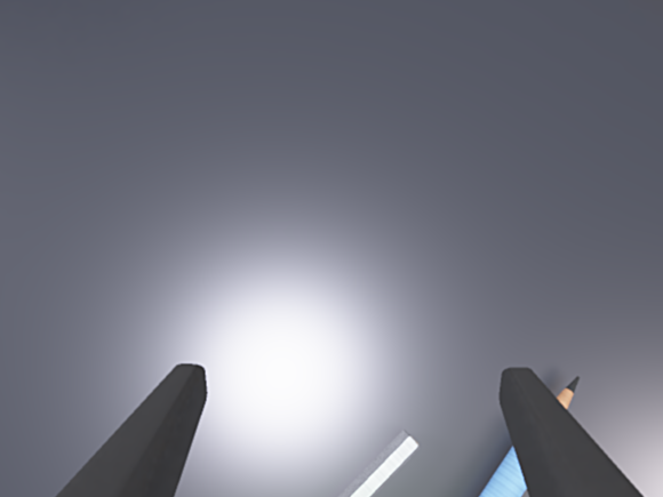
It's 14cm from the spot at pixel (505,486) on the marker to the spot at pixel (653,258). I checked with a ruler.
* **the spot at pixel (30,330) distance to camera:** 27cm
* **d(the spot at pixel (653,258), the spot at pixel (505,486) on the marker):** 14cm
